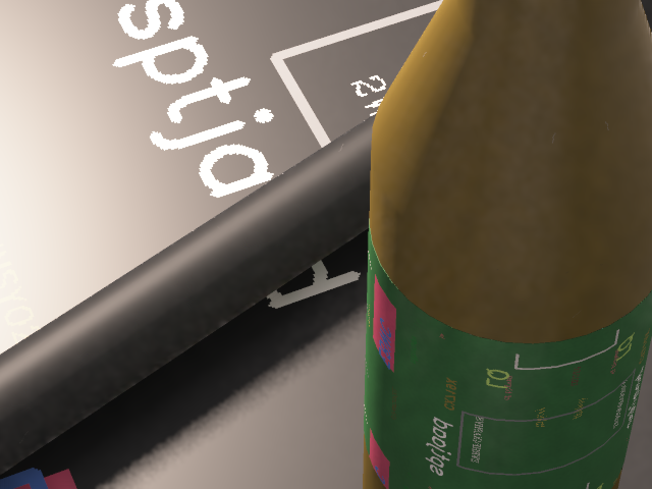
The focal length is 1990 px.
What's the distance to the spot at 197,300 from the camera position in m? It's about 0.499 m away.
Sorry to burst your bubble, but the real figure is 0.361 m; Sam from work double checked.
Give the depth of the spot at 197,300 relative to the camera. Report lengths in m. 0.361 m.
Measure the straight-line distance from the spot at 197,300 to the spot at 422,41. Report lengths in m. I get 0.113 m.
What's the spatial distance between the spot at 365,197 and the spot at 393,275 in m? 0.101 m
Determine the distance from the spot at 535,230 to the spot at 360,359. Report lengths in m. Straight line: 0.12 m.
